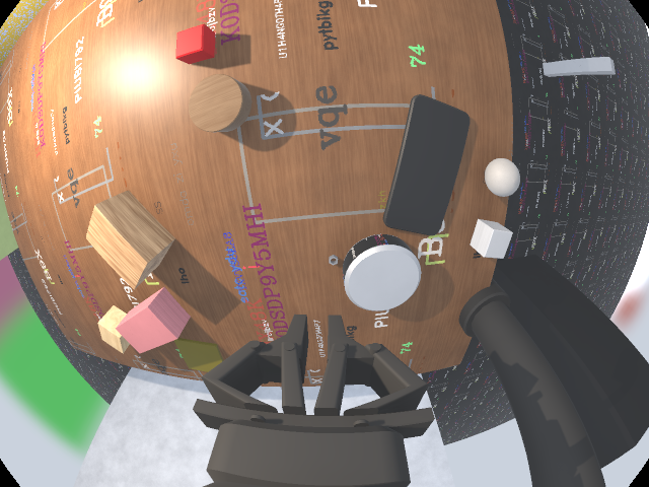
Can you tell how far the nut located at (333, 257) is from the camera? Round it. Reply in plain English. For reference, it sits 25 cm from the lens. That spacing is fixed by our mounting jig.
That's 25 cm.
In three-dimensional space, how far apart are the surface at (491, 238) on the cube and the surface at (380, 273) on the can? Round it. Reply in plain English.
It comes to 13 cm.
